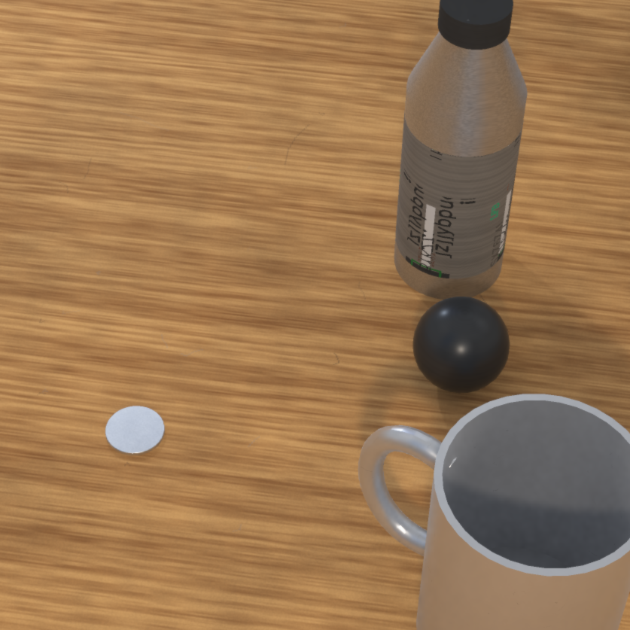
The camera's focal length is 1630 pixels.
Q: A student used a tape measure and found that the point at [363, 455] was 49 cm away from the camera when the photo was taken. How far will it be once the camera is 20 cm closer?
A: 29 cm
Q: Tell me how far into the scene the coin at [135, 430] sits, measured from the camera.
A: 55.8 cm
